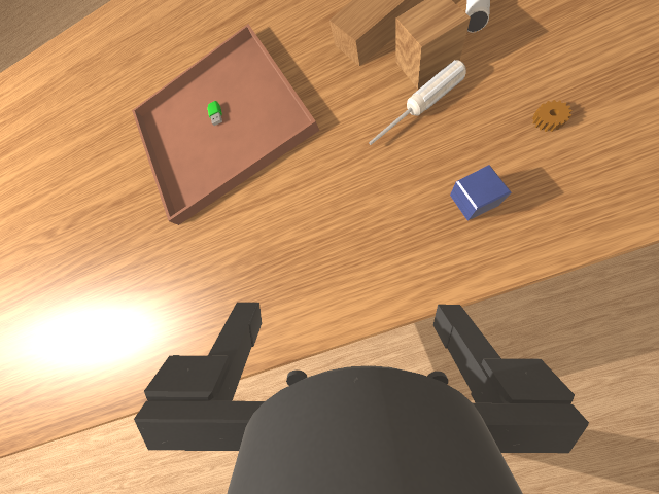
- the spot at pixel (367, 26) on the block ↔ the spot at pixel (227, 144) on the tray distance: 7.8 inches
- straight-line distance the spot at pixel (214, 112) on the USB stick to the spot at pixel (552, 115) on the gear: 13.8 inches
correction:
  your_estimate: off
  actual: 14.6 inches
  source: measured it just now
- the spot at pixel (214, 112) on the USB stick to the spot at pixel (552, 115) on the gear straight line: 14.6 inches
